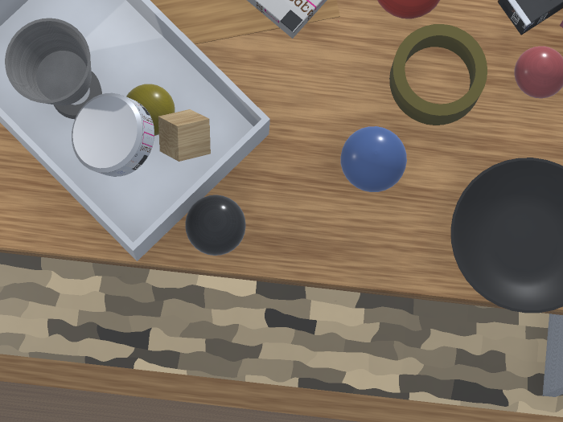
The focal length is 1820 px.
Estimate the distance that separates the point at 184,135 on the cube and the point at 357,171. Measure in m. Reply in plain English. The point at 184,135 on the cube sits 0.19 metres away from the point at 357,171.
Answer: Straight-line distance, the point at 184,135 on the cube to the point at 357,171: 0.19 metres.
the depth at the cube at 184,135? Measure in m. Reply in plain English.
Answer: The distance from the camera to the cube at 184,135 is 1.94 metres.
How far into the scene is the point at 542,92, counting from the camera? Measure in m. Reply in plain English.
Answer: The depth of the point at 542,92 is 2 metres.
